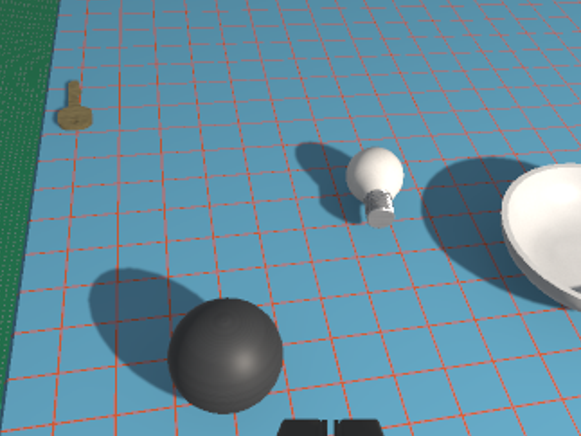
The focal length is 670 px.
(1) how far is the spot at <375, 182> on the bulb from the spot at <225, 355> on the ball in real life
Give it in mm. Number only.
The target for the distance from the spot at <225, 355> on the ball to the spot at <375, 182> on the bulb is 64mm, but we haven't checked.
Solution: 129
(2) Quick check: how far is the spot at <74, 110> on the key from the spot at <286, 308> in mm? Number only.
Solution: 180
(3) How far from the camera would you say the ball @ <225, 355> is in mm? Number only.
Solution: 234
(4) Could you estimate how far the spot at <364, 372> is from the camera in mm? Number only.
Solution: 276
